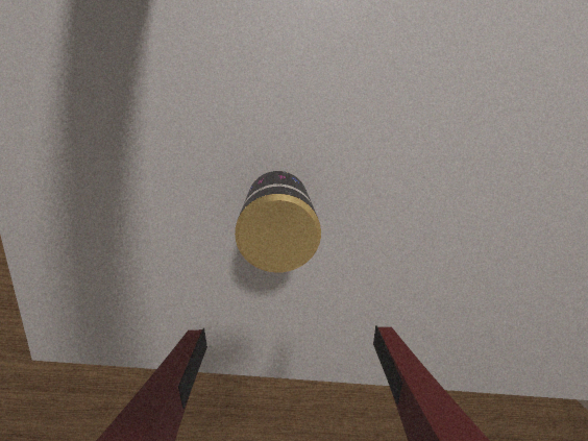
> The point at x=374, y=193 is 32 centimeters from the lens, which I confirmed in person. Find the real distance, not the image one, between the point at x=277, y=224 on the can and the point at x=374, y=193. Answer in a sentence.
It comes to 16.5 centimeters.
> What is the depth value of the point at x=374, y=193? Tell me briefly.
32 centimeters.
